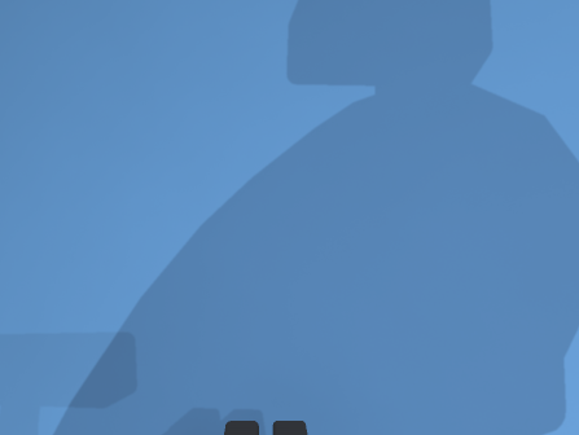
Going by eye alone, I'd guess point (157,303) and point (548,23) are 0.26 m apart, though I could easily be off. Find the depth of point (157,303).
approximately 0.193 m

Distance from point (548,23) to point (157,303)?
approximately 0.193 m

